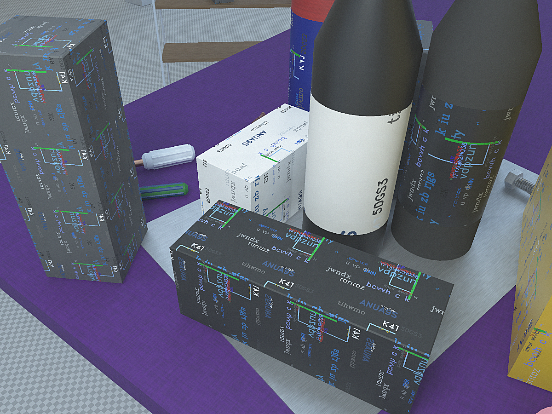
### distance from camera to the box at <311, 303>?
305mm

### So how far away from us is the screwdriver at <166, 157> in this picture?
542mm

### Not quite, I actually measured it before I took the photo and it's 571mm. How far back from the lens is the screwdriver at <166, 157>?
571mm

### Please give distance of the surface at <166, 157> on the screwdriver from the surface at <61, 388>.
844mm

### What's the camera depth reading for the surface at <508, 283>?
443mm

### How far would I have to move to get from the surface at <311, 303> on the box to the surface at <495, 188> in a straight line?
338mm

